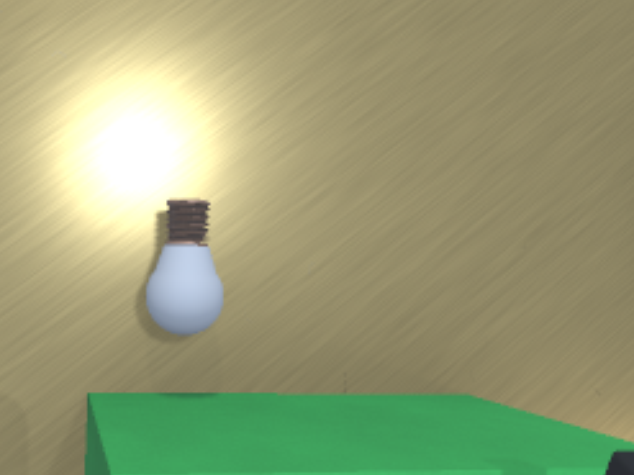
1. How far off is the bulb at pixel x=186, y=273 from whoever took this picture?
14.6 centimetres
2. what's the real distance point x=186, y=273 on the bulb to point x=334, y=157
6.3 centimetres
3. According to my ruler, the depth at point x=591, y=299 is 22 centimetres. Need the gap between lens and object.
22 centimetres
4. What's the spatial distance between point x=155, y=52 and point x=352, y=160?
6.6 centimetres
